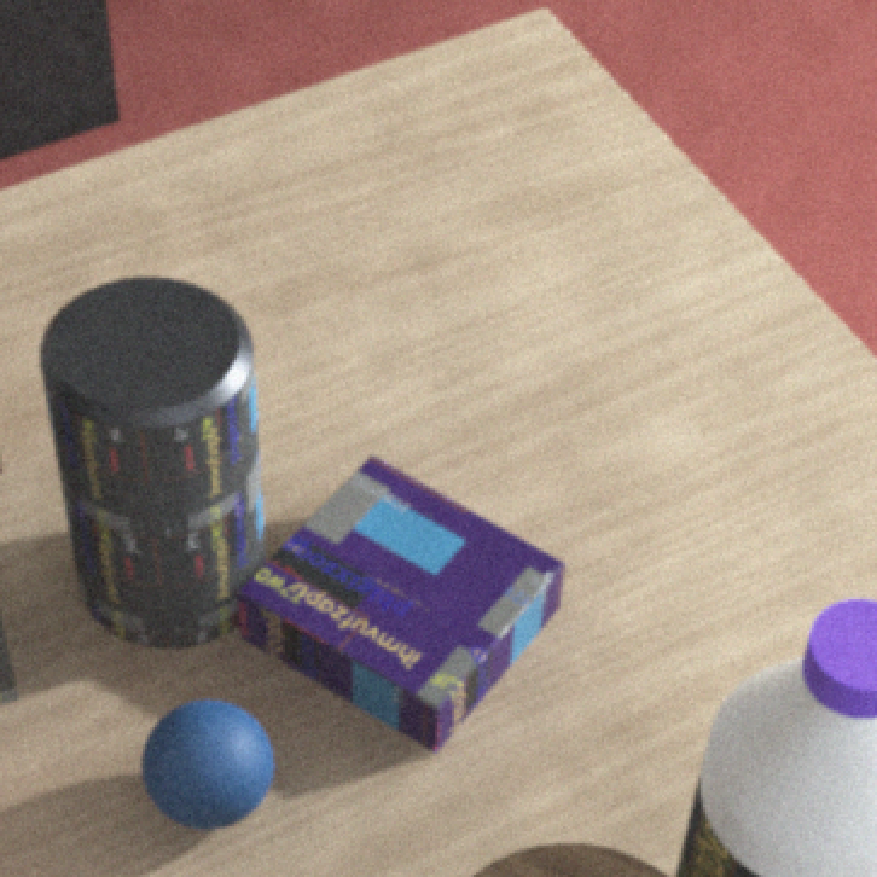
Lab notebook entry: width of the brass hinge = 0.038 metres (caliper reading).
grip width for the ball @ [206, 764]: 0.042 metres
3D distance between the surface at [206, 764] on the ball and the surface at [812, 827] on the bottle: 0.211 metres
